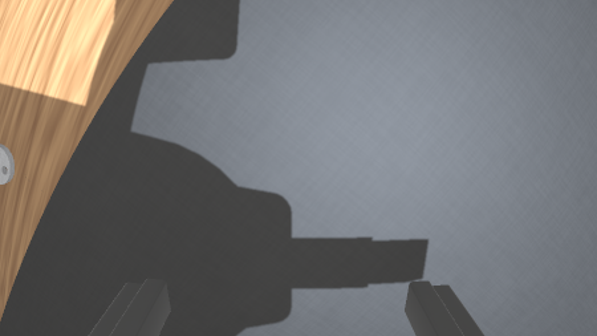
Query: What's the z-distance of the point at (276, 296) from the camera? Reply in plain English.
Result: About 14.5 cm.
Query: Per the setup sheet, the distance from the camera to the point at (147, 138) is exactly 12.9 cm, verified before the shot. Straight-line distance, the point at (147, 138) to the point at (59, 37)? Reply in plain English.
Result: 5.8 cm
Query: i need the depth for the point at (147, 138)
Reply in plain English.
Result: 12.9 cm.
